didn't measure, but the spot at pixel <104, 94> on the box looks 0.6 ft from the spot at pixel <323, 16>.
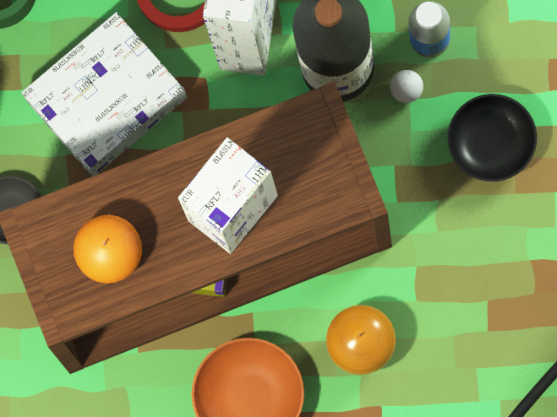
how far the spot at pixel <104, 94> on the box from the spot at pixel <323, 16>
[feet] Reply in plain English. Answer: Just about 1.2 ft.
